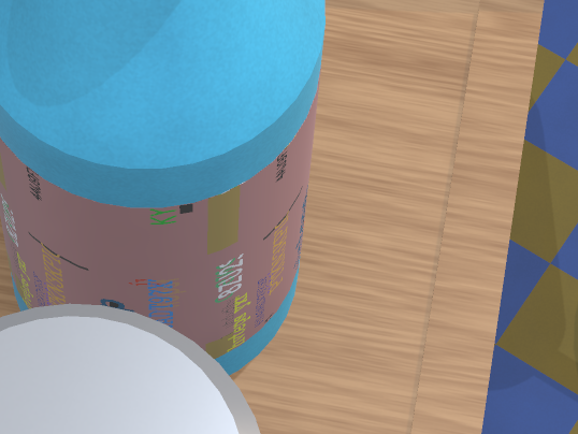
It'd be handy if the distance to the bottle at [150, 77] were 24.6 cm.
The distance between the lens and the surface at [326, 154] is 52.3 cm.
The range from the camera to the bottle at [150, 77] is 38.3 cm.
